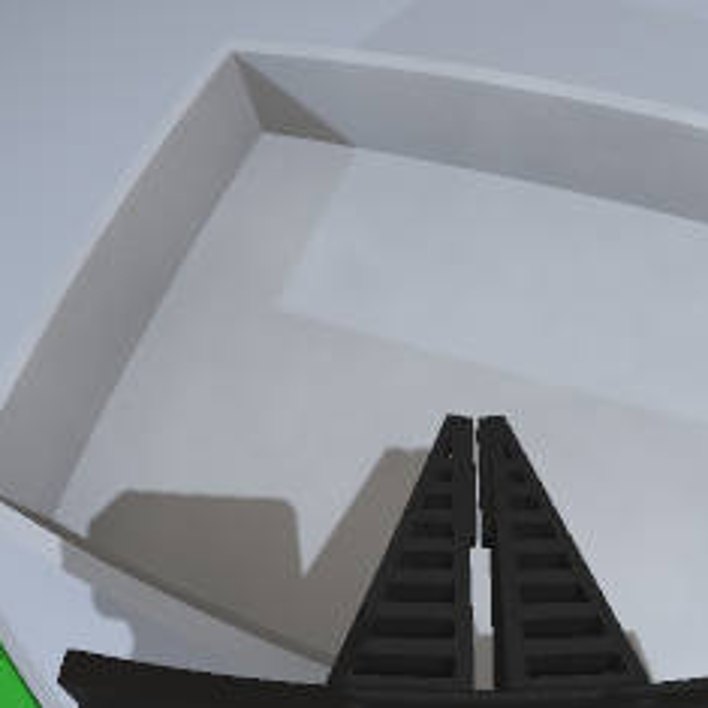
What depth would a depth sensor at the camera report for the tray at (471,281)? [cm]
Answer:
19.2 cm.
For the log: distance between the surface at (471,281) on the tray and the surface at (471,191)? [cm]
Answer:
3.4 cm.
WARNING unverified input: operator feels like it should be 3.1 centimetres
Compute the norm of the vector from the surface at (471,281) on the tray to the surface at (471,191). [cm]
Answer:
3.4 cm.
